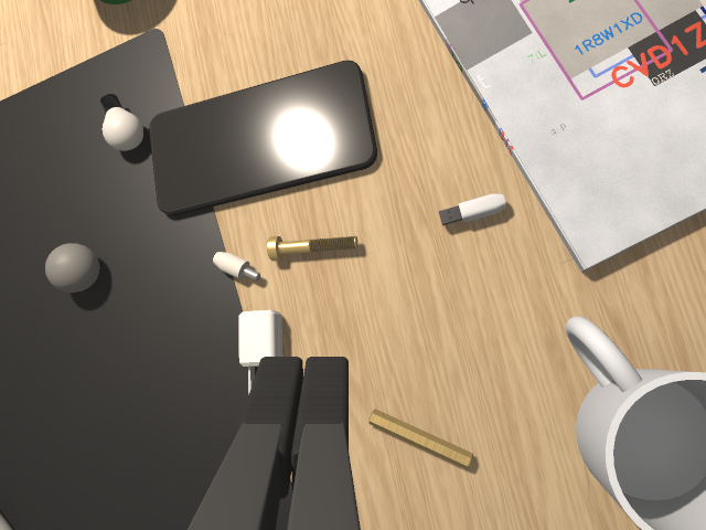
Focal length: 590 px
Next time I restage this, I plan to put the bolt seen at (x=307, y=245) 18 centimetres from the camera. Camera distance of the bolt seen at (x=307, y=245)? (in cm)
35.9 centimetres
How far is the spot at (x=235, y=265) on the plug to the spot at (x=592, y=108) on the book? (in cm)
22.8 centimetres
